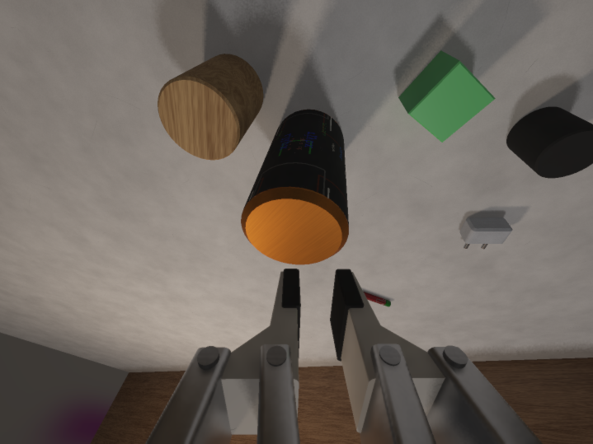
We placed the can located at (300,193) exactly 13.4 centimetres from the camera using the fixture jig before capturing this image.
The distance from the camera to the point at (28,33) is 21.2 centimetres.
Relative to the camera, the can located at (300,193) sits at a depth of 13.4 centimetres.
